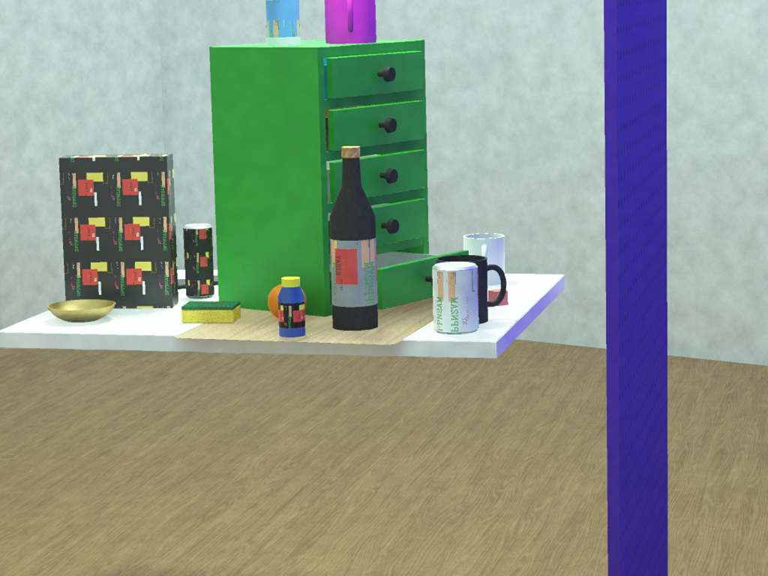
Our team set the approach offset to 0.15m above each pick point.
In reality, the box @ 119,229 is 0.2m wide.
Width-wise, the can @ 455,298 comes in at 0.07m.
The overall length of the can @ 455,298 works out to 0.12m.
